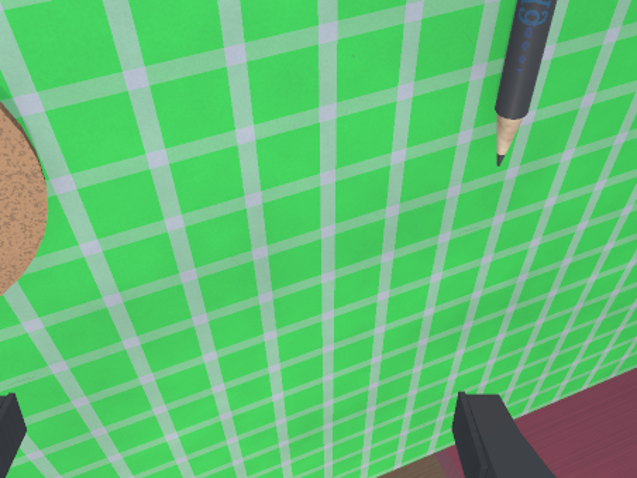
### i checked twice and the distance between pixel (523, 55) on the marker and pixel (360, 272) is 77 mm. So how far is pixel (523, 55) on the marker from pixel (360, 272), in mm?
77 mm, going by the figure you gave.

